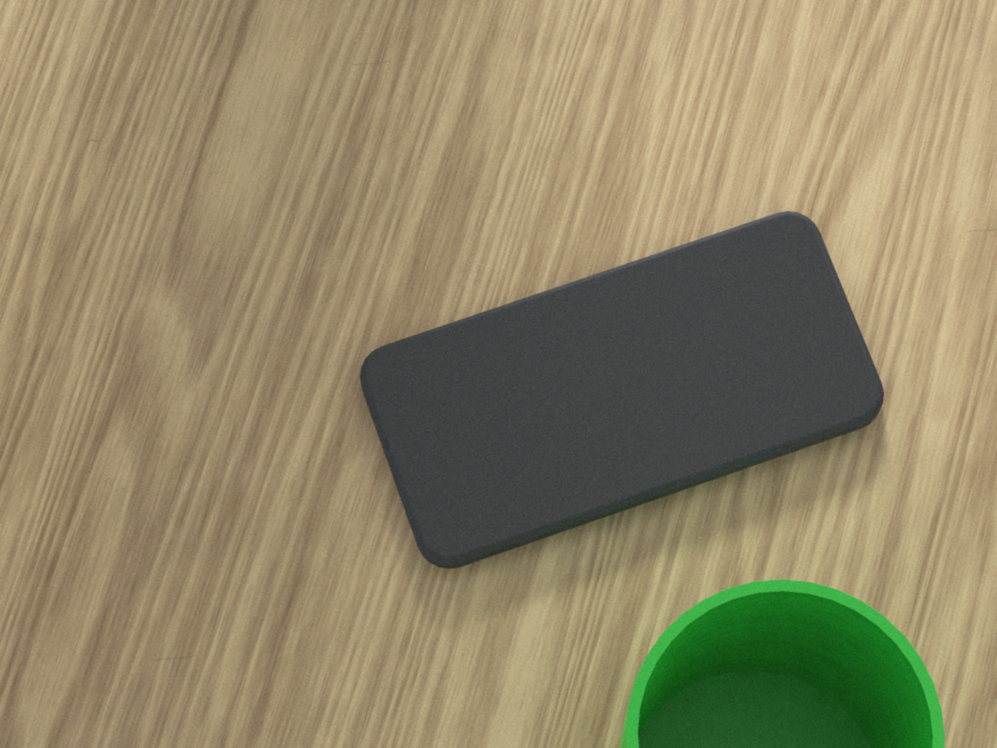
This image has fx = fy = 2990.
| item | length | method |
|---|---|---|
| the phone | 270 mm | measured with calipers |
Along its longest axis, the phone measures 270 mm.
